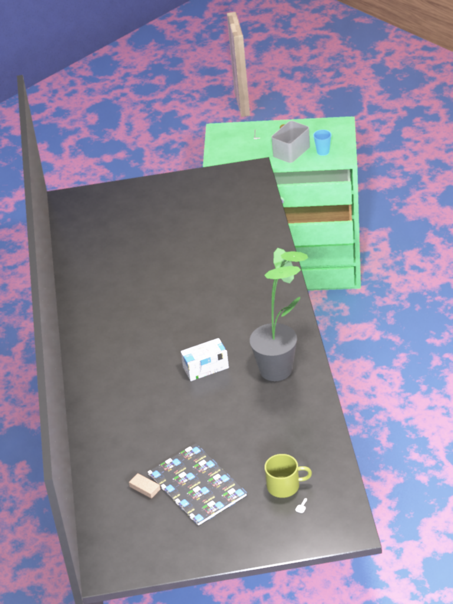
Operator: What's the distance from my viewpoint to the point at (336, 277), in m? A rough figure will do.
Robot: 5.6 meters
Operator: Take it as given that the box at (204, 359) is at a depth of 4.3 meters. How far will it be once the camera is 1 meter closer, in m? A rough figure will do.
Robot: 3.3 meters
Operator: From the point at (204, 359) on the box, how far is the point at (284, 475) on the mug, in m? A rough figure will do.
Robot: 0.5 meters
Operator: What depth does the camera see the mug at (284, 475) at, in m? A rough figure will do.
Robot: 4 meters
